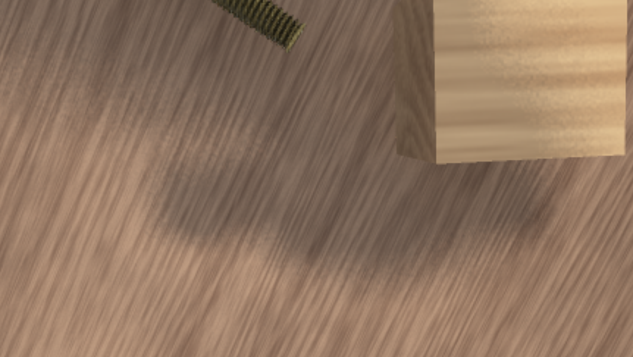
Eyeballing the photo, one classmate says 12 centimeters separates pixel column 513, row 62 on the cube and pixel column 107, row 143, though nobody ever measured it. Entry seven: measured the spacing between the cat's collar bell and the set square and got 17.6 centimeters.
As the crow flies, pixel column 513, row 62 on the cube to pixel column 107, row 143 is 13.9 centimeters.
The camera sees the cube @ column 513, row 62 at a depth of 15.9 centimeters.
